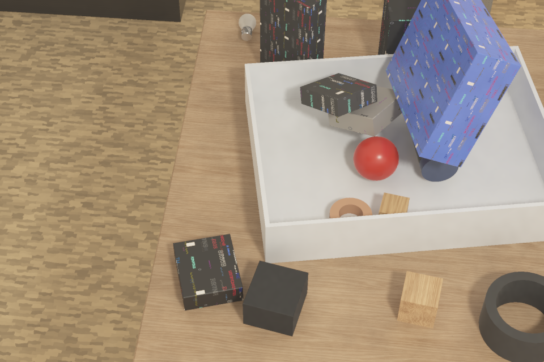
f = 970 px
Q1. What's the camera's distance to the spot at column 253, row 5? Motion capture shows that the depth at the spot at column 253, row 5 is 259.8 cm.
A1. 259.8 cm.

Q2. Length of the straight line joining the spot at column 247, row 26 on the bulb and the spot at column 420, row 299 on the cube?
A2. About 48.1 cm.

